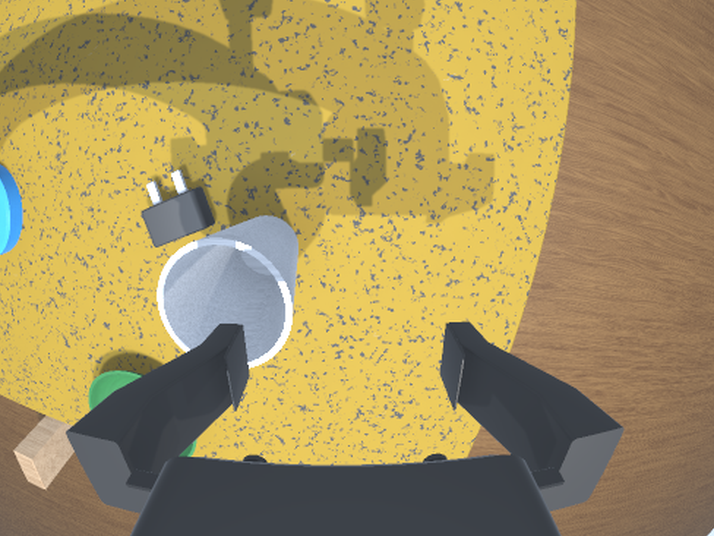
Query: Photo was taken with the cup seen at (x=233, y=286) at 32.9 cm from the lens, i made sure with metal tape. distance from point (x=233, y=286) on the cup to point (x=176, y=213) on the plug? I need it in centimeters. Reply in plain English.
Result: In the real scene, point (x=233, y=286) on the cup and point (x=176, y=213) on the plug are separated by 9 cm, point to point.
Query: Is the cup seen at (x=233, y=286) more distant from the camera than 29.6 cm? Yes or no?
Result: Yes
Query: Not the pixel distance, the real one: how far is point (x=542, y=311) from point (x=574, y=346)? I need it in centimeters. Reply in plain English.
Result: The straight-line distance between point (x=542, y=311) and point (x=574, y=346) is 32.5 cm.
